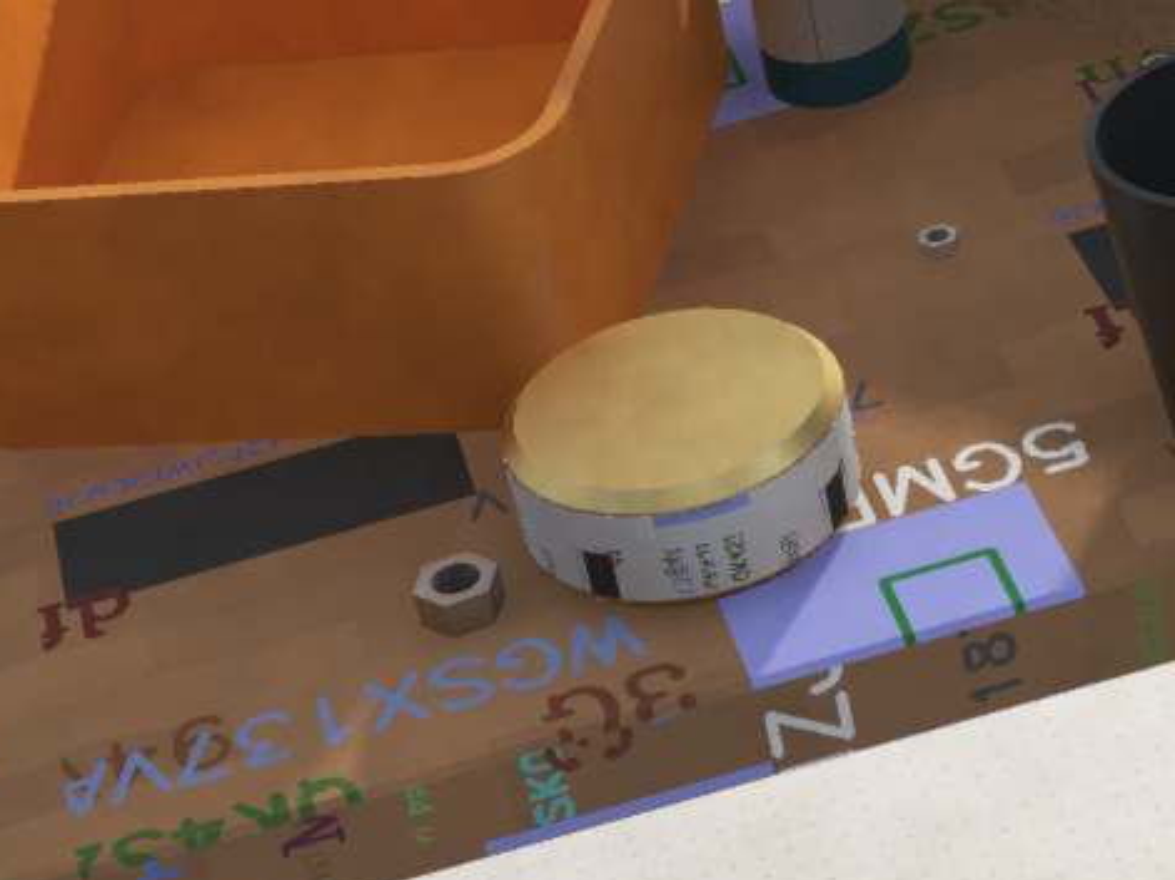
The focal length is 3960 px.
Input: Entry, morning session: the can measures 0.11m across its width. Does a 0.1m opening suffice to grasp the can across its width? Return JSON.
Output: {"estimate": false}
